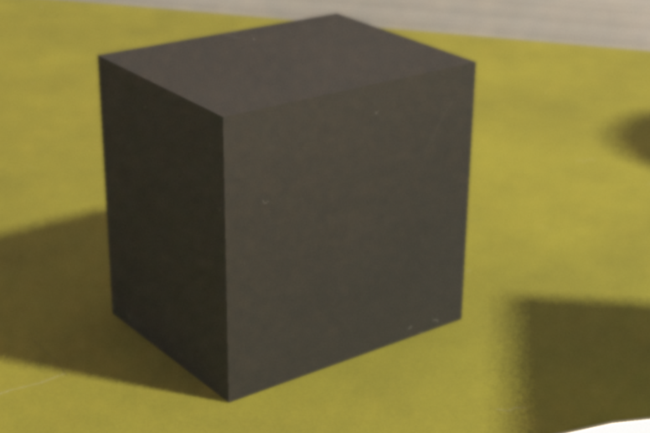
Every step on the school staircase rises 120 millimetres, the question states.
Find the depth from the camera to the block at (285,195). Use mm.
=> about 281 millimetres
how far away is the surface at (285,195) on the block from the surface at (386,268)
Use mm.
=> about 37 millimetres
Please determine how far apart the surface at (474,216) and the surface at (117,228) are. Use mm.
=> about 115 millimetres
